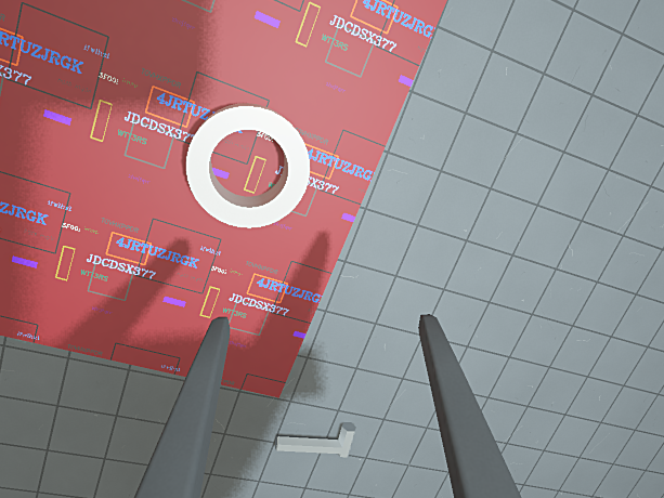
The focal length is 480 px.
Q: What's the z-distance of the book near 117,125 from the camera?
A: 19.7 cm
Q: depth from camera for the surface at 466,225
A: 25.9 cm
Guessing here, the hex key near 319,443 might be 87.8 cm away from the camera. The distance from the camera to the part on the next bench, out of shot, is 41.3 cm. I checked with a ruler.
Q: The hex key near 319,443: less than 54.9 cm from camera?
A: yes
